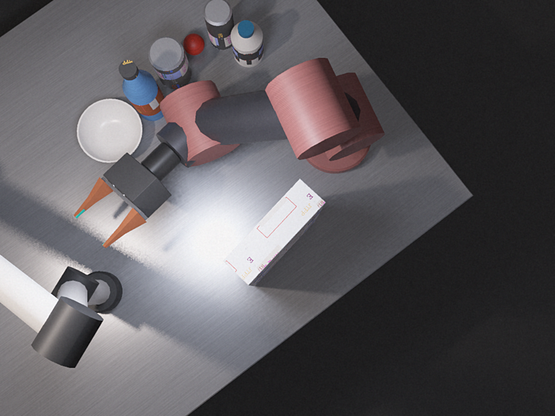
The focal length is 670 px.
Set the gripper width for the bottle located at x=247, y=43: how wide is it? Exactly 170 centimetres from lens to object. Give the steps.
Distance ≈ 170.0 cm (given)
Opposite edges: (231, 44), (263, 42)
Size in pixels = √((263 - 231)² + (44 - 42)²) = 32 px
True size = distance × size in pixels / focal length = 170.0 × 32 / 670 = 8.1 cm
